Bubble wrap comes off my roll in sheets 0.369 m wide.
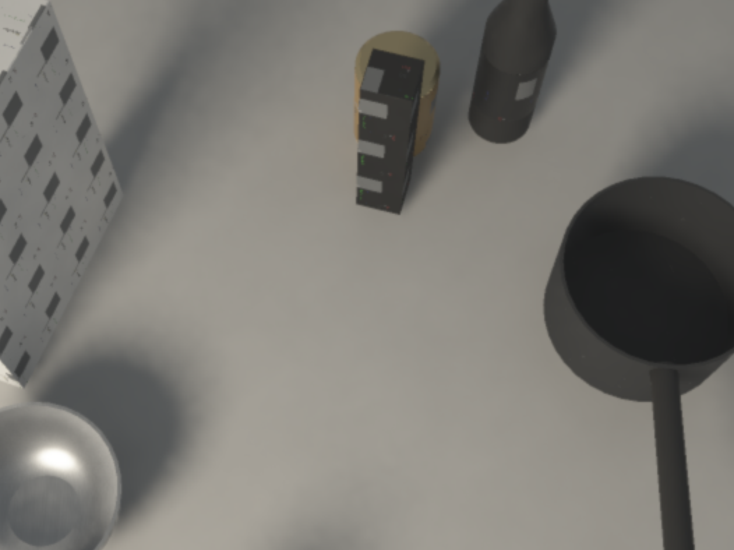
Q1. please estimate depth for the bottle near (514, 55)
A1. About 0.942 m

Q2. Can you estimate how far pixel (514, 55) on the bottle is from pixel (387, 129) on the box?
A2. About 0.129 m

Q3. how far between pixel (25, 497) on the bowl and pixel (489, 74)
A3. About 0.53 m

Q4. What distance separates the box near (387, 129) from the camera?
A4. About 0.907 m

